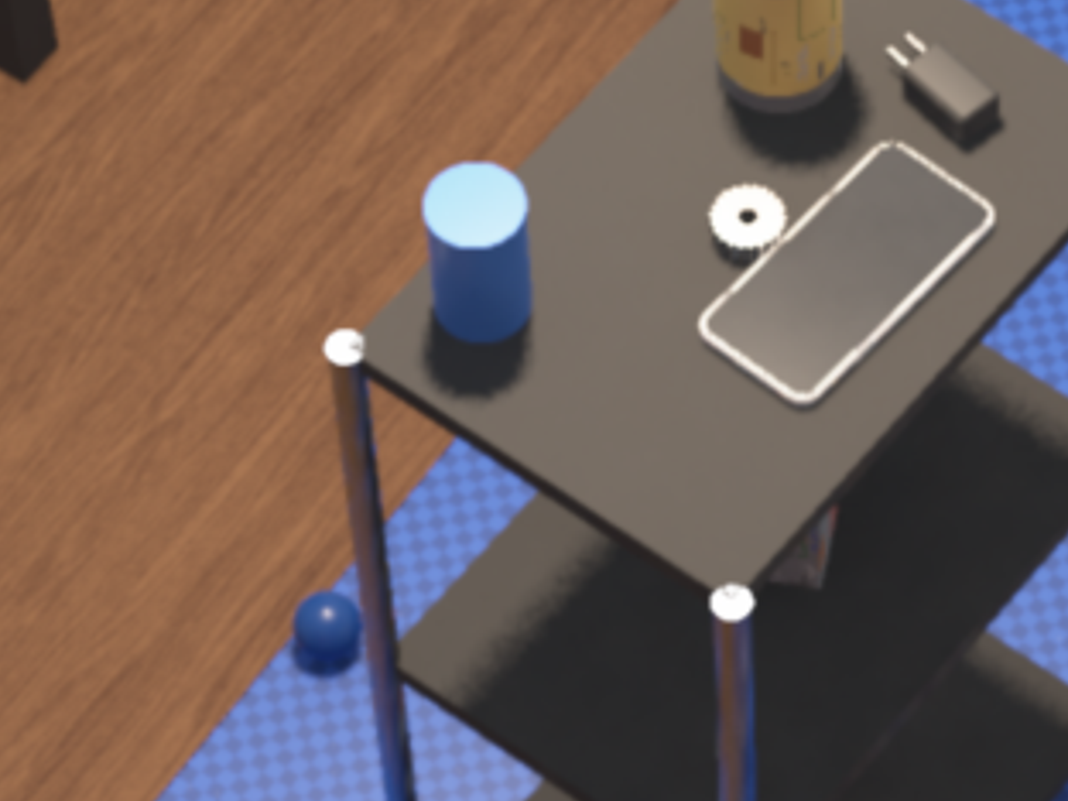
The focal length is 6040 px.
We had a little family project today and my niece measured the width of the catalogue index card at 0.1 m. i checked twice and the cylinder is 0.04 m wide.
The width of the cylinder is 0.04 m.
